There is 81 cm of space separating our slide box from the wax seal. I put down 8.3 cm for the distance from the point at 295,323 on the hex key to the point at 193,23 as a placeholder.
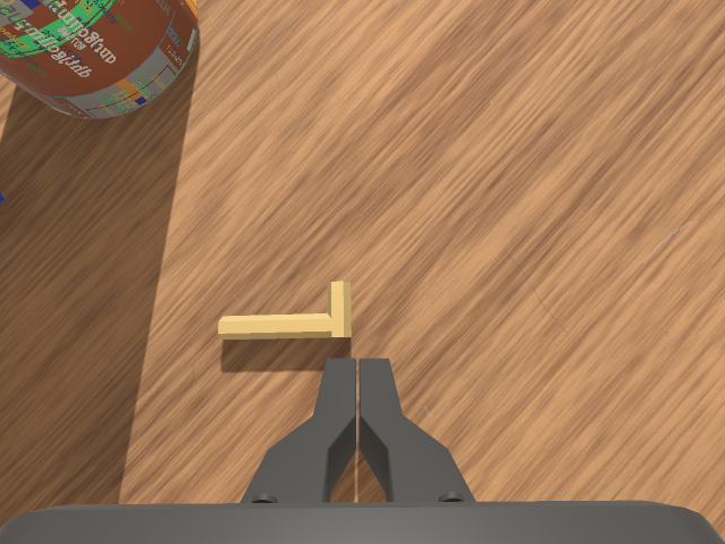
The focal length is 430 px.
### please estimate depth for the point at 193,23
The point at 193,23 sits about 16.1 cm away.

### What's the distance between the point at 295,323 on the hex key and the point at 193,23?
Somewhere around 11.8 cm.

